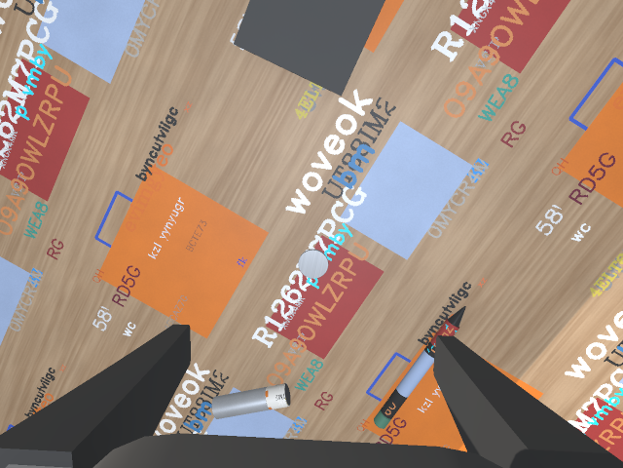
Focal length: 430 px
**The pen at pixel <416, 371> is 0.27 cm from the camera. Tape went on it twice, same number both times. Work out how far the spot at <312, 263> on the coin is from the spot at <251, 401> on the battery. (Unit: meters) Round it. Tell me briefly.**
0.1 m

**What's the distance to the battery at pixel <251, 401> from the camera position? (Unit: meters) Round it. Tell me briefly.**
Roughly 0.28 m.

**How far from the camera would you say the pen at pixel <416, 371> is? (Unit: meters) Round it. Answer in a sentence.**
I think there's been a mix-up: it looks like 0.27 m, not 0.27 cm.

